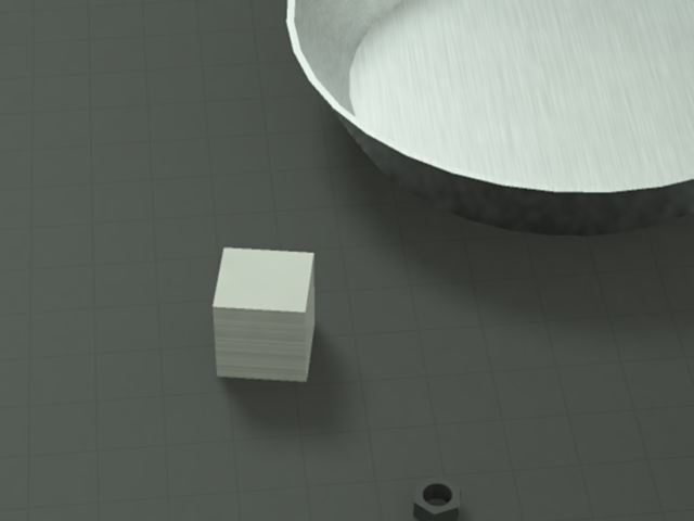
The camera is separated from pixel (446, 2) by 0.98 meters.
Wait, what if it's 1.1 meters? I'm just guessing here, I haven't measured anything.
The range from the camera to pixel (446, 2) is 0.98 meters.
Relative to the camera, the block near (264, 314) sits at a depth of 0.79 meters.
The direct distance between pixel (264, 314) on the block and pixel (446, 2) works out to 0.25 meters.
